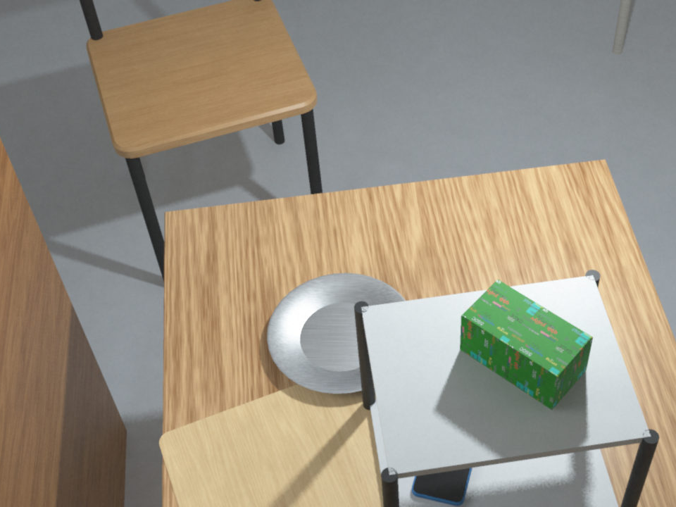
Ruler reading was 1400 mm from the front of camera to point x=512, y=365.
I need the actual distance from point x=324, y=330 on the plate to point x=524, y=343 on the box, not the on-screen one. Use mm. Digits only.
543
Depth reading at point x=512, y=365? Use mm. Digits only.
1400
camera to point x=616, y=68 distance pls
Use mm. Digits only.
3468
